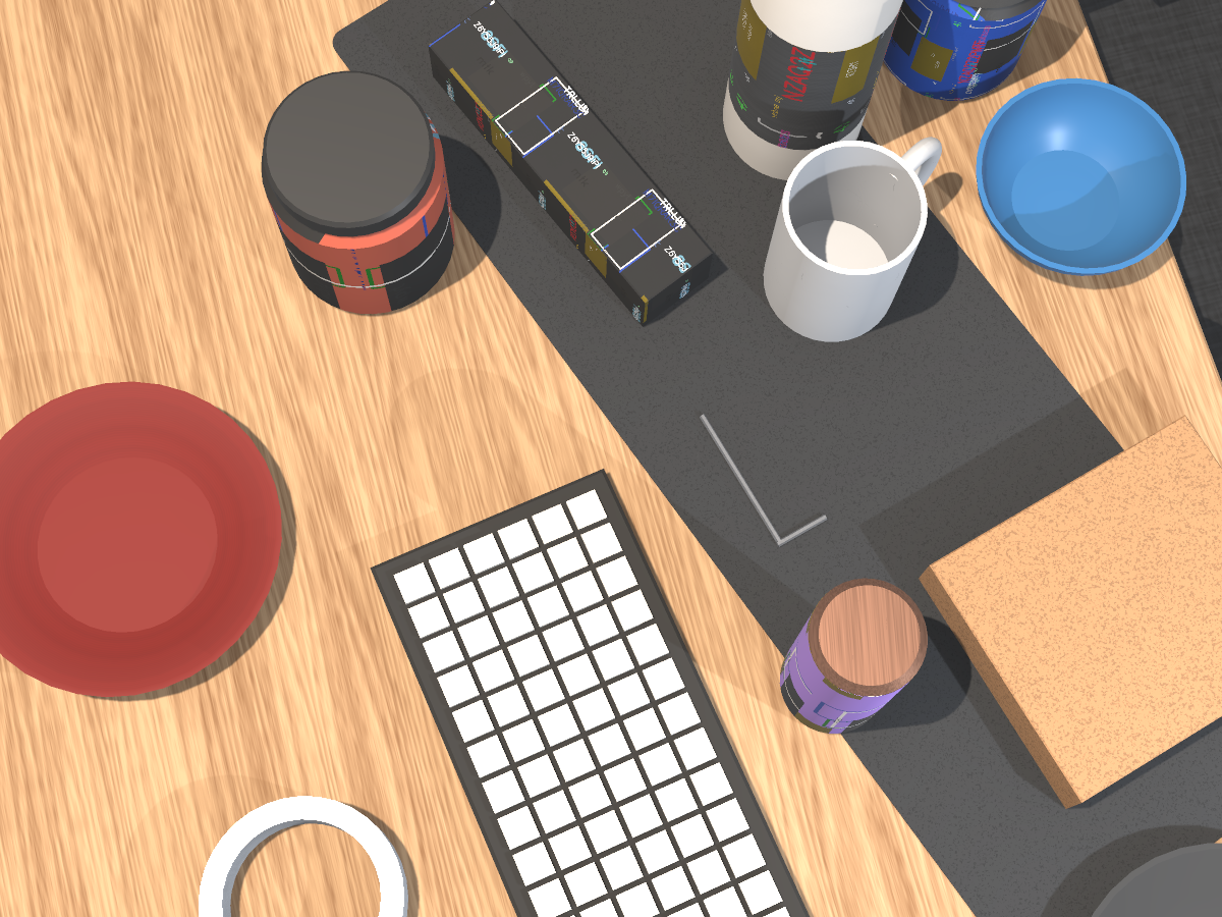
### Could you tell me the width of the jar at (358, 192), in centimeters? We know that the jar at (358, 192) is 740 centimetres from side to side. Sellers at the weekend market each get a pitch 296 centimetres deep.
I think there's been a mix-up: it looks like 8.6 centimetres, not 740 centimetres.

